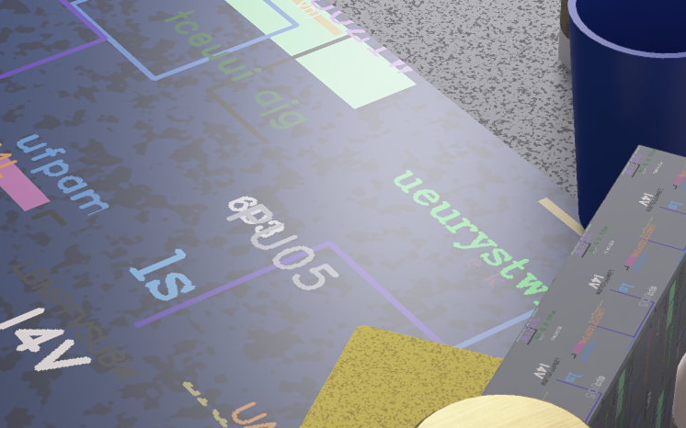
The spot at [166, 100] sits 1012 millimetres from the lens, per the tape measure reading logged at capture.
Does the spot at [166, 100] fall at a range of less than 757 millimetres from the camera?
no
